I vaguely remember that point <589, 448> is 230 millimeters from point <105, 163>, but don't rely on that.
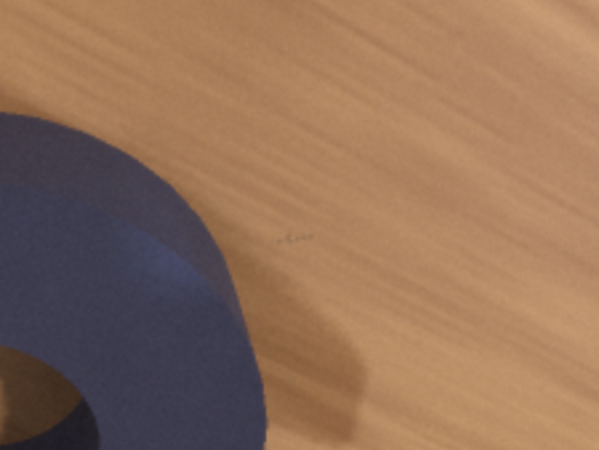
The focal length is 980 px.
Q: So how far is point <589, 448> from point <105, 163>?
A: The distance from point <589, 448> to point <105, 163> is 88 millimeters.
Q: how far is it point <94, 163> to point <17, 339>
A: The 3D distance between point <94, 163> and point <17, 339> comes to 22 millimeters.
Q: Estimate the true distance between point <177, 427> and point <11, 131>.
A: The direct distance between point <177, 427> and point <11, 131> works out to 40 millimeters.
